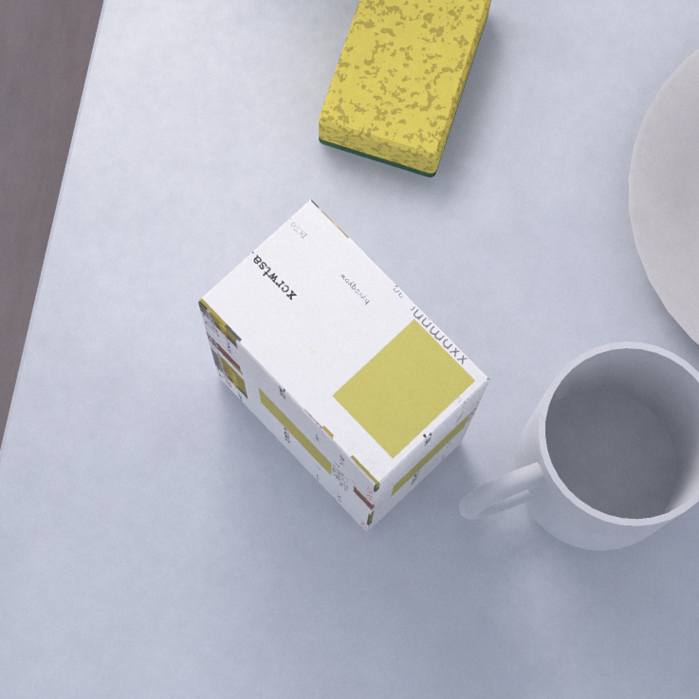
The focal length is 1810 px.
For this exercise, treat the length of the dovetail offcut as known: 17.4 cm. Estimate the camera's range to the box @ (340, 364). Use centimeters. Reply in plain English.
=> In camera coordinates, the box @ (340, 364) has a depth of 73.9 cm.
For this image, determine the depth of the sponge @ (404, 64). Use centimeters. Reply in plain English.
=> In camera coordinates, the sponge @ (404, 64) has a depth of 89.7 cm.
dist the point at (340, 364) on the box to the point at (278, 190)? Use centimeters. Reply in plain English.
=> The direct distance between the point at (340, 364) on the box and the point at (278, 190) works out to 20.1 cm.
